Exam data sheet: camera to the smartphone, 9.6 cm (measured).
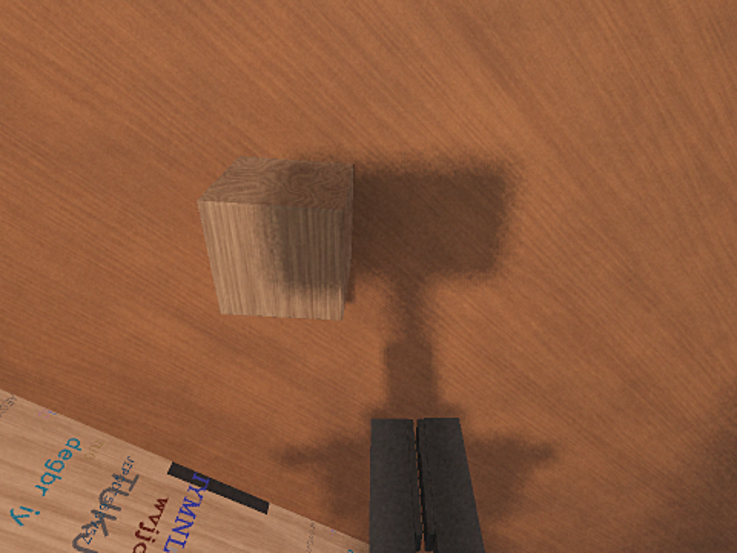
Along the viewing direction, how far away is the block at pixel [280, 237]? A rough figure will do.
about 13 cm
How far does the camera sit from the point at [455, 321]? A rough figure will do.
about 21 cm
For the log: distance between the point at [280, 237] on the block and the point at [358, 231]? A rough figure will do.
about 5 cm
